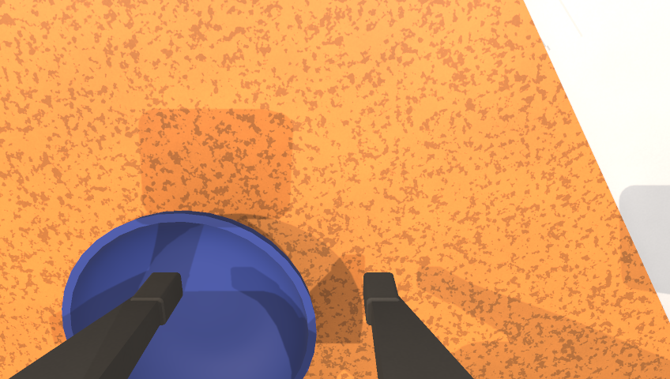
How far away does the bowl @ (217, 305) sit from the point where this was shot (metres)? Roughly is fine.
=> 0.18 m.
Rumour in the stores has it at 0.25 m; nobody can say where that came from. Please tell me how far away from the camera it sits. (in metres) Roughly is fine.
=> 0.18 m.
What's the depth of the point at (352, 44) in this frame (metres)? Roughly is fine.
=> 0.16 m.
